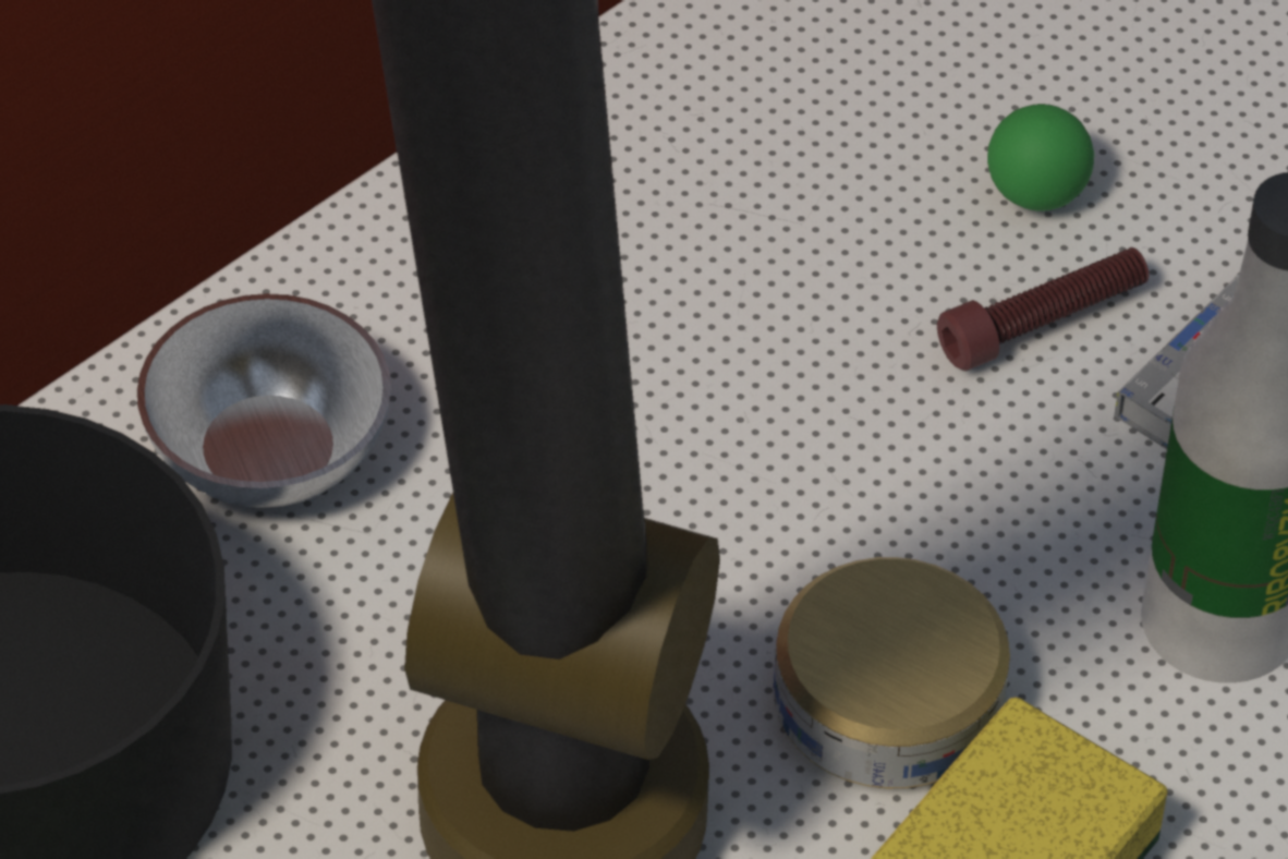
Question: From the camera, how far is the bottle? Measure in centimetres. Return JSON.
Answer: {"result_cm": 161}

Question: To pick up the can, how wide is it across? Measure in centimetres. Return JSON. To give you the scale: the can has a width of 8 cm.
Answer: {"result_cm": 8}

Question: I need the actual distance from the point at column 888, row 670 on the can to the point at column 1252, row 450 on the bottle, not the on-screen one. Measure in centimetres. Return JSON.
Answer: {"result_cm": 15}

